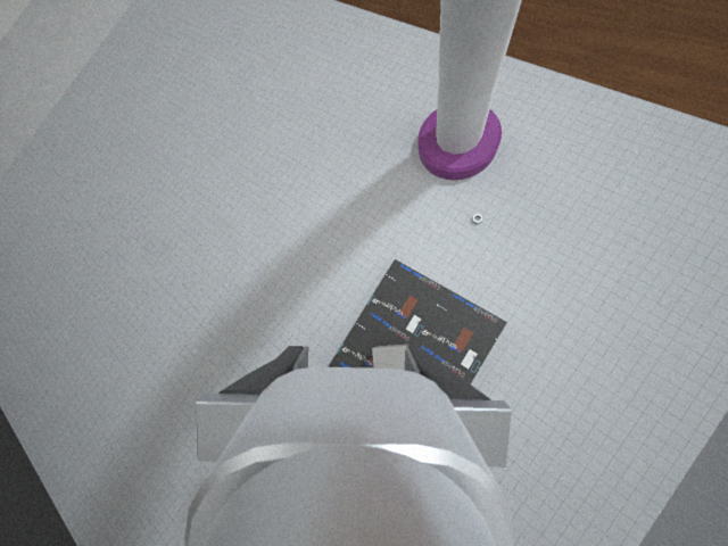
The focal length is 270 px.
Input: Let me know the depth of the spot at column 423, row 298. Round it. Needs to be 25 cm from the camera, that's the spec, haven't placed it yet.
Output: 28 cm.
